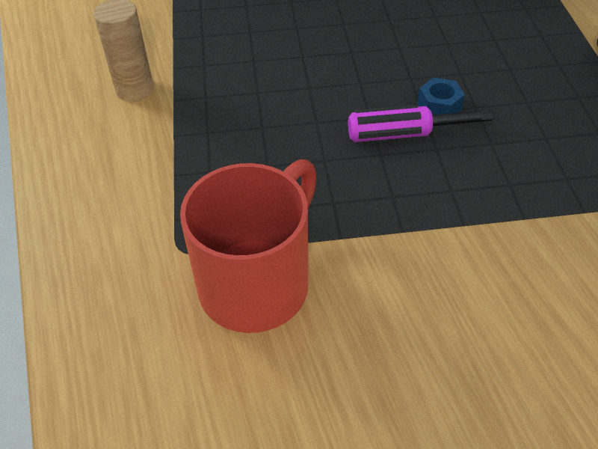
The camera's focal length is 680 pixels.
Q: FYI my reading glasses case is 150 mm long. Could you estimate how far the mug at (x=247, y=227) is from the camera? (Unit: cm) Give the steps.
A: Real span ≈ 10.7 cm
Edges: (248, 163), (248, 332)
Span in the image = 332 - 163 = 169 px
Distance from the camera = focal length × real span / span in the image = 680 × 10.7 / 169 = 43.1 cm
